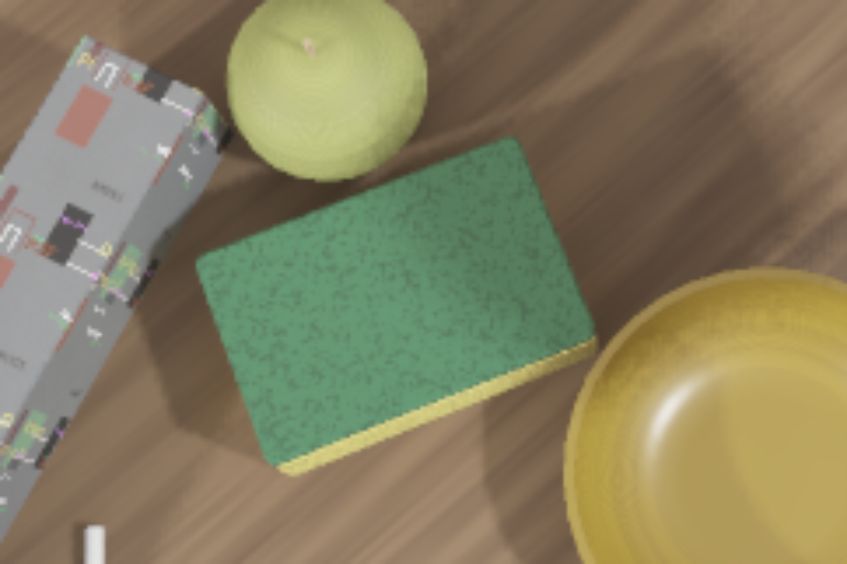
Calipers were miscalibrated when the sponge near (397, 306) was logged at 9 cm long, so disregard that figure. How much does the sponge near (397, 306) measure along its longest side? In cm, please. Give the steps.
Depth ≈ 56.6 cm
Endpoints: (237, 369), (559, 240)
Size in the image = √((559 - 237)² + (369 - 240)²) = 347 px
Focal length ≈ 1920 px
Real size = depth × size in the image / focal length = 56.6 × 347 / 1920 = 10.2 cm
